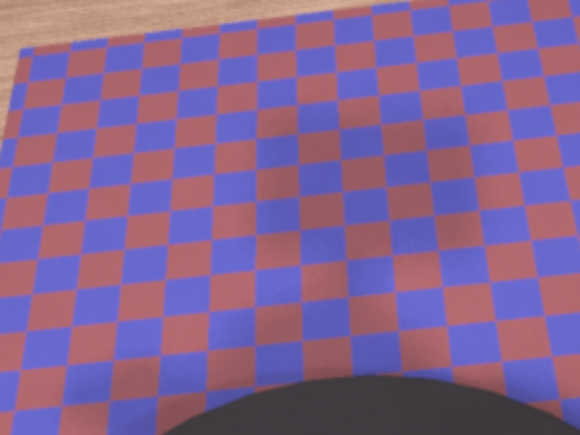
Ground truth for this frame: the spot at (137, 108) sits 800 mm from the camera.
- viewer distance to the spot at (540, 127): 732 mm
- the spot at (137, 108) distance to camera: 800 mm
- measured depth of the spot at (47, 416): 650 mm
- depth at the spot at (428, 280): 669 mm
